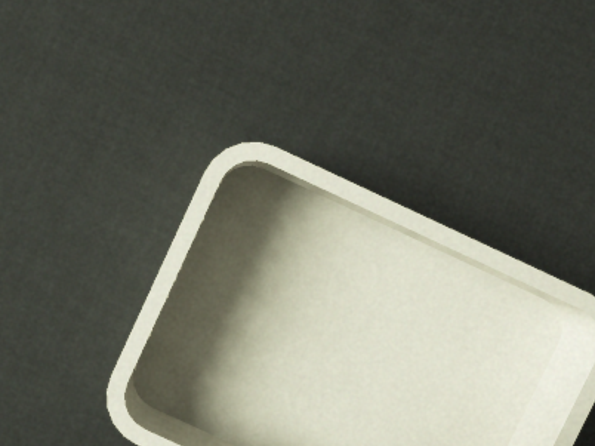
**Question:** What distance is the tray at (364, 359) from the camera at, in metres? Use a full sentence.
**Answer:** The tray at (364, 359) sits 0.238 m from the camera.

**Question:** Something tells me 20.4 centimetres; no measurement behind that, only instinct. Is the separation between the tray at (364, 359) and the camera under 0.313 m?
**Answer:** Yes.

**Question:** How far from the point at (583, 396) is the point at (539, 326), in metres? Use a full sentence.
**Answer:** Measured point to point, the point at (539, 326) and the point at (583, 396) are 0.029 m apart.

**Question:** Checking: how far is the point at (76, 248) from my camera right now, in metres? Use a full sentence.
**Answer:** The point at (76, 248) has a depth from the camera of 0.231 m.

